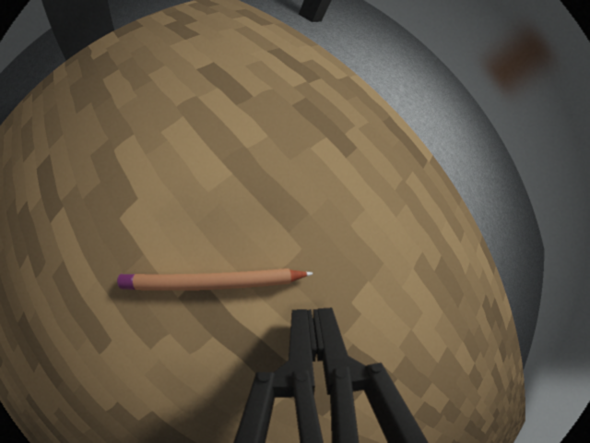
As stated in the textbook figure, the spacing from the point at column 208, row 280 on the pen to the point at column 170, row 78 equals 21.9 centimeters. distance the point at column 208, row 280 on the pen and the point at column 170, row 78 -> The stated value is 21.9 centimeters.
